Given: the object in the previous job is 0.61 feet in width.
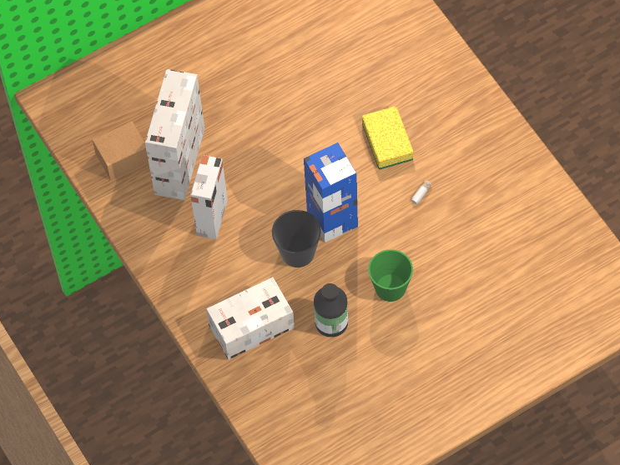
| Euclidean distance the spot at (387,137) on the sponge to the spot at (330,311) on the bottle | 1.3 feet. |
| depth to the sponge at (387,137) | 14.1 feet. |
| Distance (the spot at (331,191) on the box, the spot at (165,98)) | 1.1 feet. |
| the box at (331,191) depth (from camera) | 13.4 feet. |
